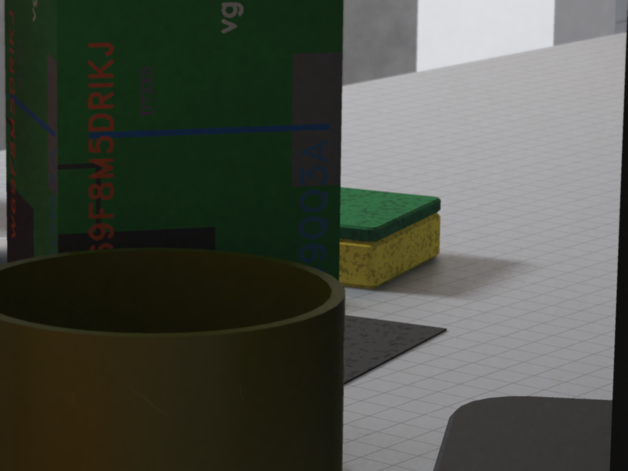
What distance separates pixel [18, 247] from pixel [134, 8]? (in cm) Approximately 8.7 centimetres.
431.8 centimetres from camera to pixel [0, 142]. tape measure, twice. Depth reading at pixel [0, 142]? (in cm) It's 431.8 centimetres, as stated.
